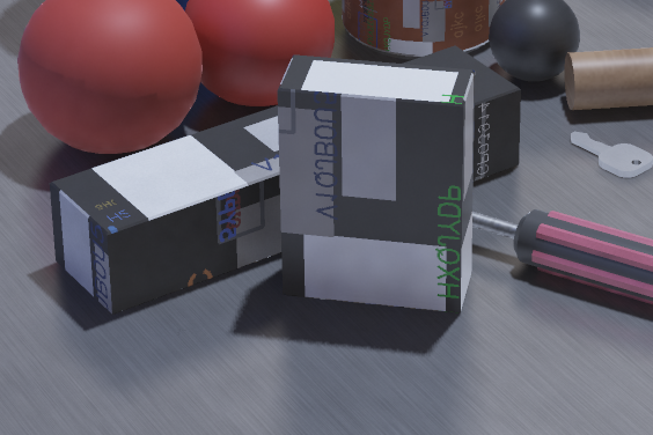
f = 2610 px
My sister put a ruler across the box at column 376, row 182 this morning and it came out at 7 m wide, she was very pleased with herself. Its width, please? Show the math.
7 m can't be right, so I'll go by the picture.
Distance ≈ 98.2 cm
Edge pixels: (280, 182), (472, 185)
Apparent span = sqrt((472 - 280)^2 + (185 - 182)^2) = 192 px
True span = distance * apparent span / focal length = 98.2 * 192 / 2610 = 7.2 cm
